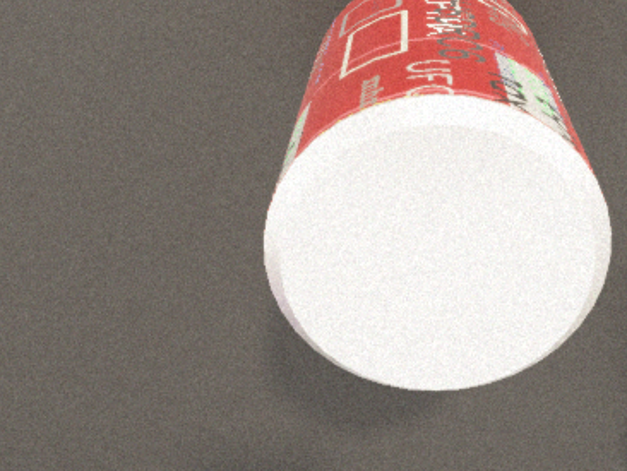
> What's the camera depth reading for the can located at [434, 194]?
About 154 mm from the camera.
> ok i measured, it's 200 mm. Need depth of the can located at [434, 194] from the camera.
It's 200 mm away.
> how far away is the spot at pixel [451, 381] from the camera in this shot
231 mm from the camera.
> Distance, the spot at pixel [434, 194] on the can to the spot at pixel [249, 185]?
178 mm
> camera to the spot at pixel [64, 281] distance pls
The camera is 406 mm from the spot at pixel [64, 281].
